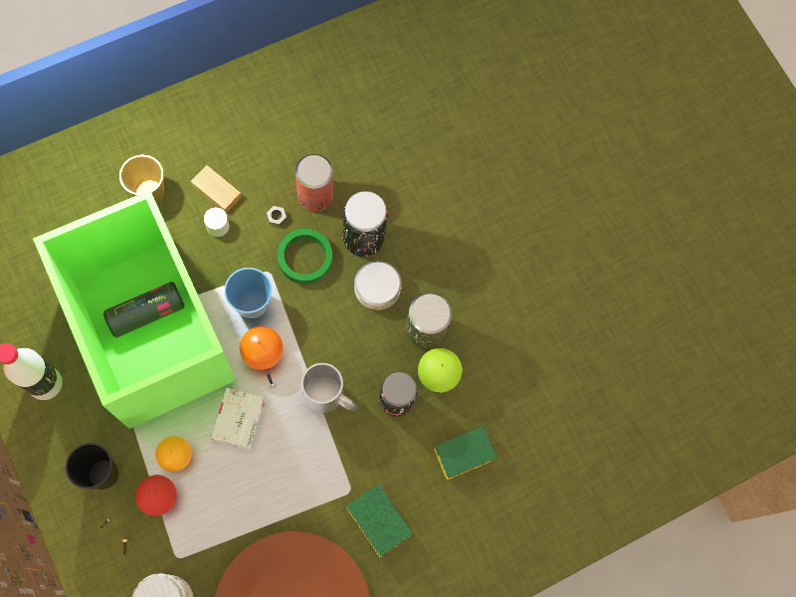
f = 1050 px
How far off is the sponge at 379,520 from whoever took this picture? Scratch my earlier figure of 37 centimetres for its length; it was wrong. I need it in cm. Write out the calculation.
Physical size ≈ 10.1 cm
Edge pixels: (362, 495), (396, 545)
Size in pixels = sqrt((396 - 362)^2 + (545 - 495)^2) = 60 px
Distance = focal length * physical size / size in pixels = 1050 * 10.1 / 60 = 176.8 cm
